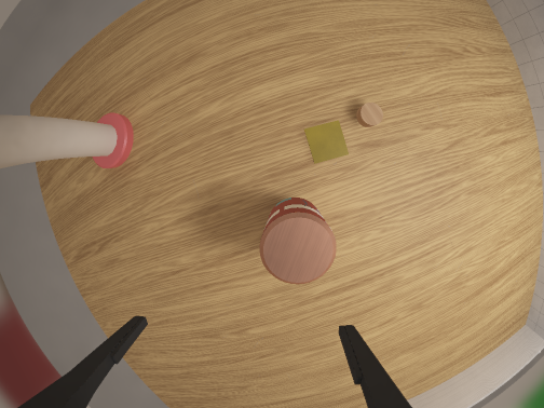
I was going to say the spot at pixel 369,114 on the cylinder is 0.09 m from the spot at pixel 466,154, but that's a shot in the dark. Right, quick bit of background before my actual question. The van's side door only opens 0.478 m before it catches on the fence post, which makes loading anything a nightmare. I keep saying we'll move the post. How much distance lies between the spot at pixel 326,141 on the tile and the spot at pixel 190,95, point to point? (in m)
0.206

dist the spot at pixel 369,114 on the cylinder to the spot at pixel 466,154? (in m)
0.197

